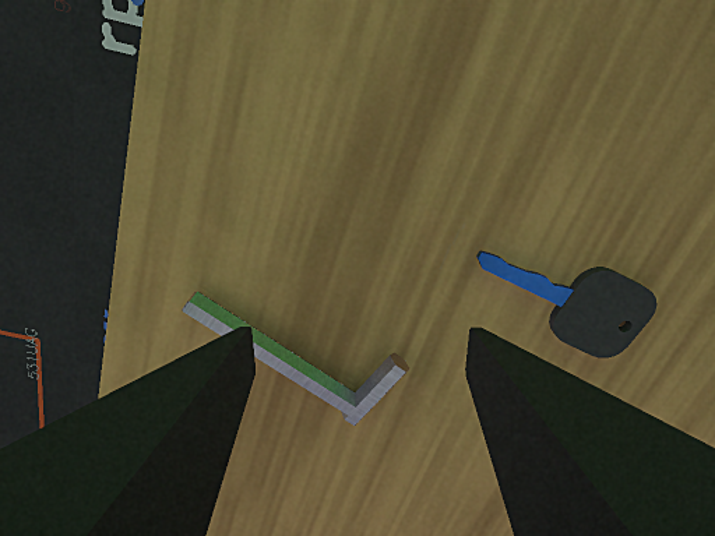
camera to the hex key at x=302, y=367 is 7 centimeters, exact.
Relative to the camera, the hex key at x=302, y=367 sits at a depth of 7 centimeters.
